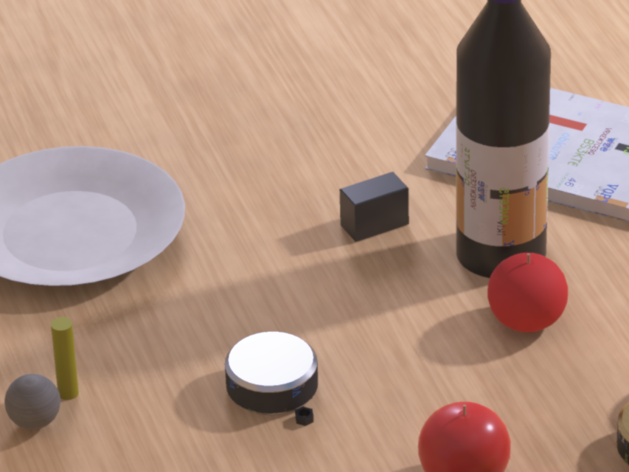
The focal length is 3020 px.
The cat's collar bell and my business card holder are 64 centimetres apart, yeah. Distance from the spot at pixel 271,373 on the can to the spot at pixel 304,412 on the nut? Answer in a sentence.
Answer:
A string stretched from the spot at pixel 304,412 on the nut to the spot at pixel 271,373 on the can would measure 5 centimetres.
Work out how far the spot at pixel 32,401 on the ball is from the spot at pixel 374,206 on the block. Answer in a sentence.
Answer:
The spot at pixel 32,401 on the ball and the spot at pixel 374,206 on the block are 43 centimetres apart.
